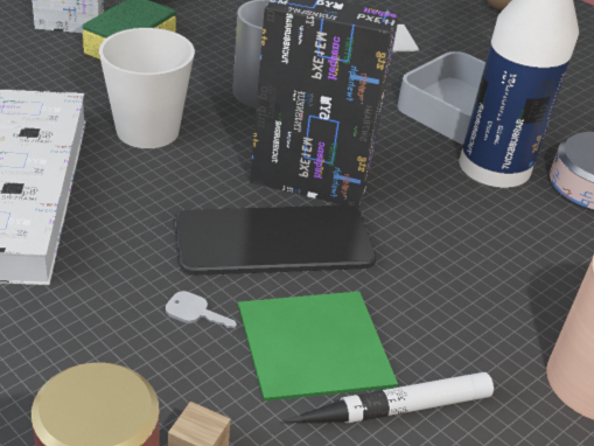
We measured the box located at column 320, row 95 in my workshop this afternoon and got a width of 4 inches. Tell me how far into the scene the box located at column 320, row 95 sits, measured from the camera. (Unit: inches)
28.8 inches
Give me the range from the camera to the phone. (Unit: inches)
29.3 inches
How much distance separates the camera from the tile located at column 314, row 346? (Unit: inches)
26.2 inches
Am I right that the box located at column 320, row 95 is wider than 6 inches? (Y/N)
N
